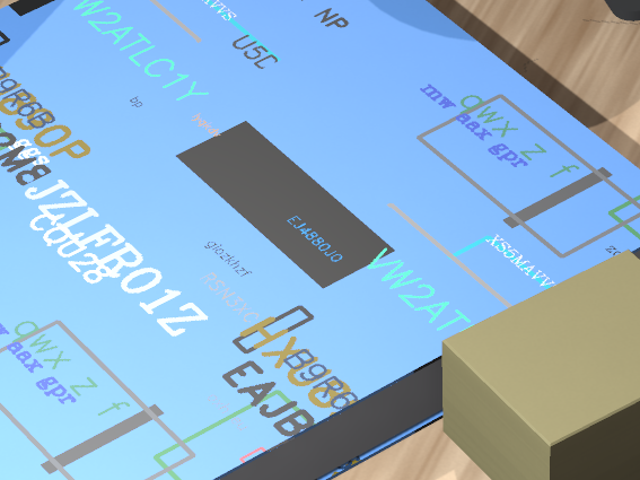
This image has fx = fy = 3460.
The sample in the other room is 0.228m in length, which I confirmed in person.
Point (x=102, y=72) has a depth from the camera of 0.847m.
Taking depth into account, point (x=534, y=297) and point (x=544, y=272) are 0.02m apart.
